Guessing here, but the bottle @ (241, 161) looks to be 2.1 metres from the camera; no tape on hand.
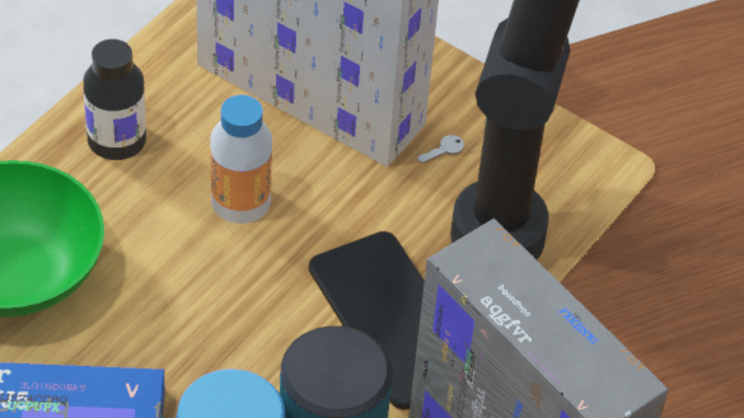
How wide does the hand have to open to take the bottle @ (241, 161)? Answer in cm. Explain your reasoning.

Depth ≈ 164.8 cm
Edges: (211, 159), (271, 159)
Size in pixels = 271 - 211 = 60 px
Focal length ≈ 2260 px
Actual size = depth × size in pixels / focal length = 164.8 × 60 / 2260 = 4.4 cm
